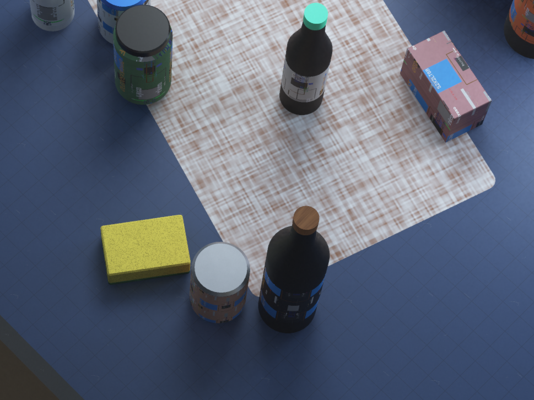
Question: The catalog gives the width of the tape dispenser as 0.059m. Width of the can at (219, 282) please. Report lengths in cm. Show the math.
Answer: Distance from the camera ≈ 219.1 cm
Edges: (190, 280), (247, 285)
Size in pixels = √((247 - 190)² + (285 - 280)²) = 57 px
Focal length ≈ 1750 px
True size = distance from the camera × size in pixels / focal length = 219.1 × 57 / 1750 = 7.1 cm
